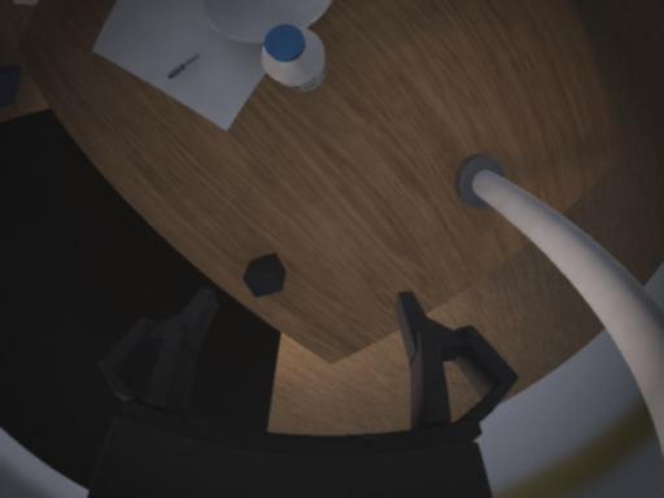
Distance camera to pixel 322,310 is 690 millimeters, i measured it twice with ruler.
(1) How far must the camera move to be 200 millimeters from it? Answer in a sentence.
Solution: That would be 490 millimeters.
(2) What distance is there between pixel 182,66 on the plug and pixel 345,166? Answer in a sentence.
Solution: It comes to 397 millimeters.
